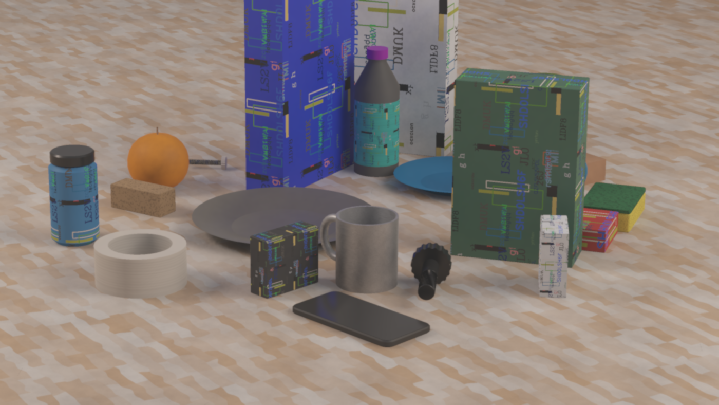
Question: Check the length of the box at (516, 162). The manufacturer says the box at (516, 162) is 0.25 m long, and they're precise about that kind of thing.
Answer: 0.25 m

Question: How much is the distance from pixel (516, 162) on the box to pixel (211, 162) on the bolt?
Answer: 0.61 m

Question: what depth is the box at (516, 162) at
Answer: 2.45 m

